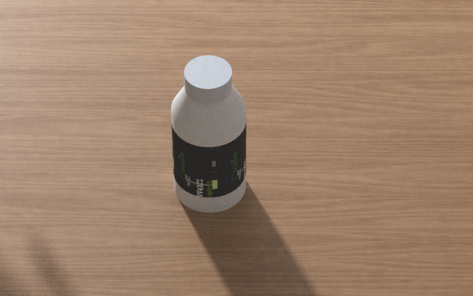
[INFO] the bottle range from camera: 45 inches
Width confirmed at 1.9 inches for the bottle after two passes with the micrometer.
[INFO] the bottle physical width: 1.9 inches
